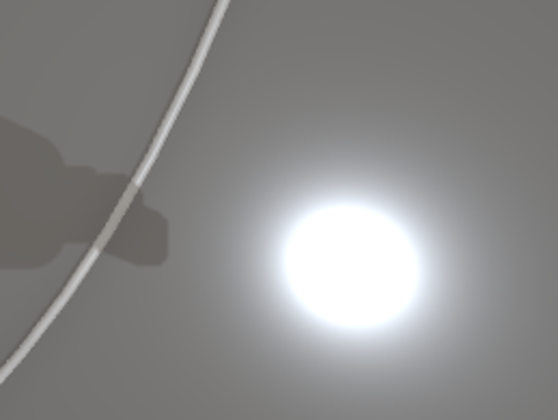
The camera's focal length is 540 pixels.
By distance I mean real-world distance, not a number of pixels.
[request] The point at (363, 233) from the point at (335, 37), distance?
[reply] Approx. 73 mm.
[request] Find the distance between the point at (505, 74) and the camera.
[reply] Approx. 220 mm.
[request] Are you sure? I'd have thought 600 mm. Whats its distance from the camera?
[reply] Approx. 220 mm.
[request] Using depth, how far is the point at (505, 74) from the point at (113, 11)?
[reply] Approx. 145 mm.
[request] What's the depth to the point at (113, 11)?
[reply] Approx. 185 mm.
